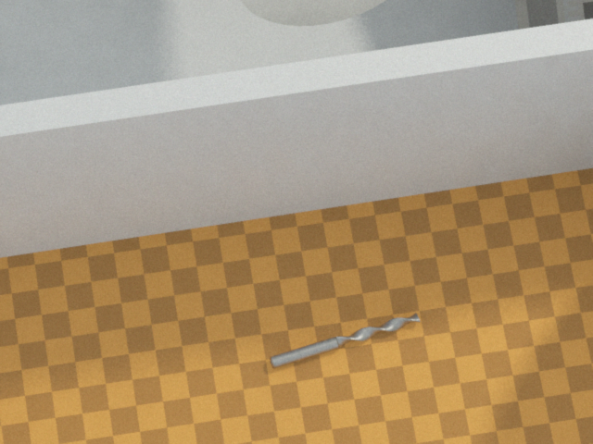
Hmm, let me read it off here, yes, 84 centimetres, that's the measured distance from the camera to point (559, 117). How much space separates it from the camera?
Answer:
84 centimetres
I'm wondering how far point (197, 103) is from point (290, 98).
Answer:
~3 centimetres
